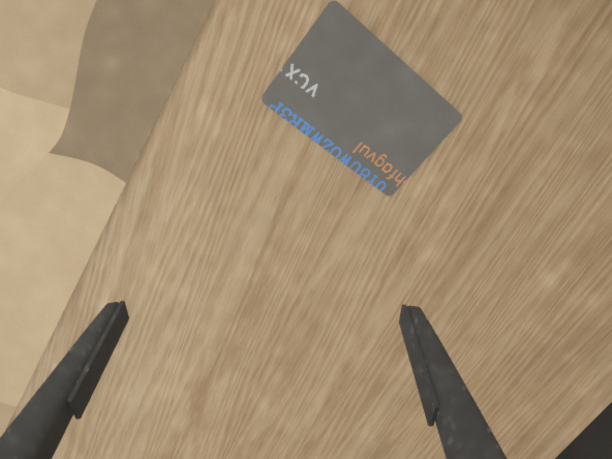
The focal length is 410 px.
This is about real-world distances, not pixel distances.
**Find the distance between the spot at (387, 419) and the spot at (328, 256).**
About 148 millimetres.

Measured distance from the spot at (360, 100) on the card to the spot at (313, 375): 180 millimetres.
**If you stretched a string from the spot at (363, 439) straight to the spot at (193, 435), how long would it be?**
About 124 millimetres.

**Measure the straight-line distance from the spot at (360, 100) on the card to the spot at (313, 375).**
180 millimetres.

